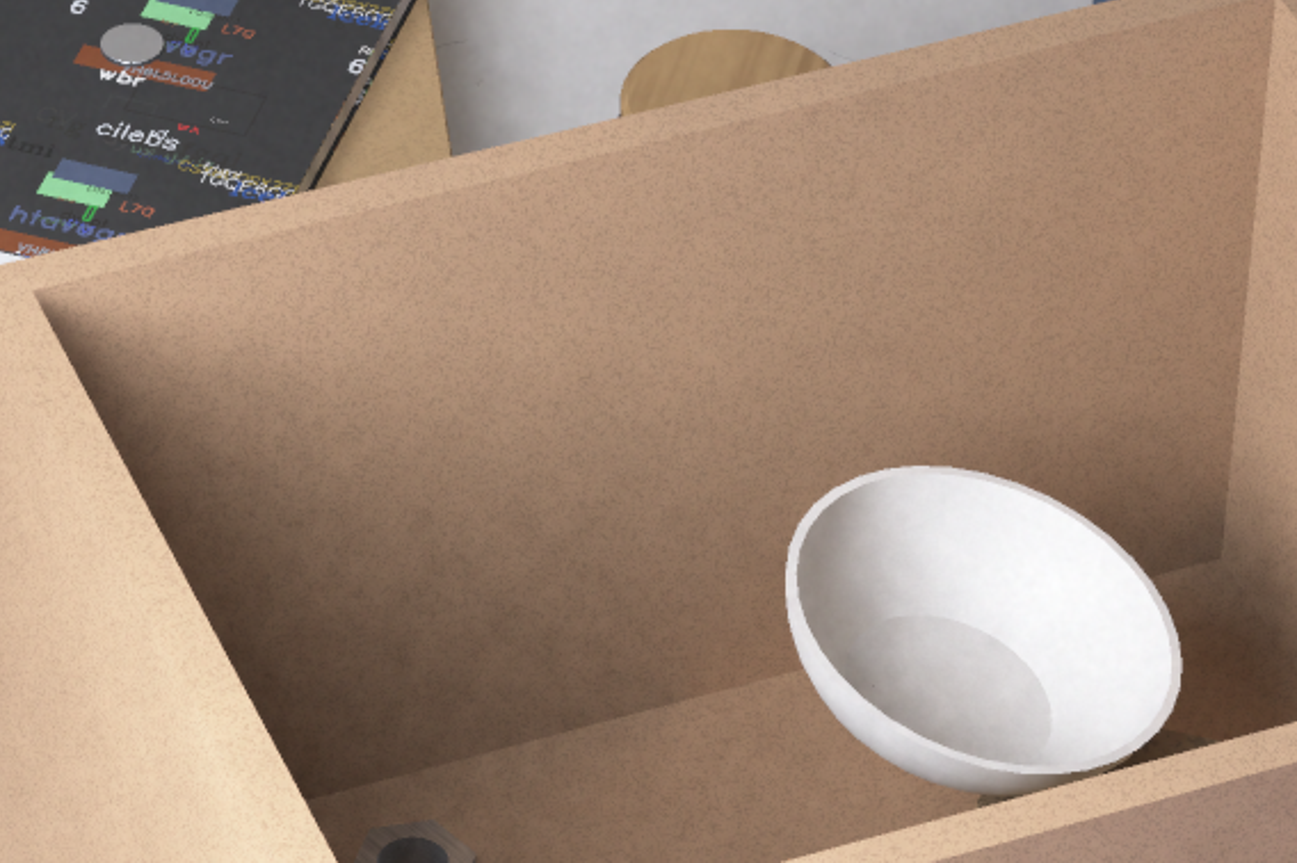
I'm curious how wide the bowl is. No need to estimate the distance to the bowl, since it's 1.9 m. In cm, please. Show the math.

Distance: about 190.0 cm (as stated)
Edges: (792, 541), (1160, 725)
Size in pixels = sqrt((1160 - 792)^2 + (725 - 541)^2) = 411 px
Focal length: about 7870 px
True size = distance * size in pixels / focal length = 190.0 * 411 / 7870 = 9.9 cm
